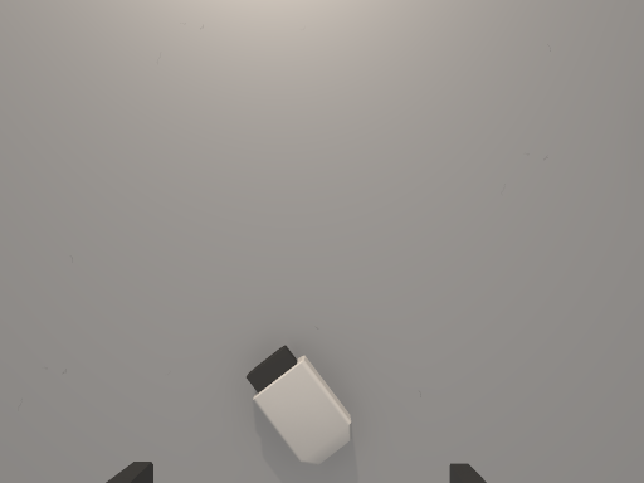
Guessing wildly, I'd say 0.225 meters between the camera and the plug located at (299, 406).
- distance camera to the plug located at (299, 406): 0.222 meters
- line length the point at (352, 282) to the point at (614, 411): 0.127 meters
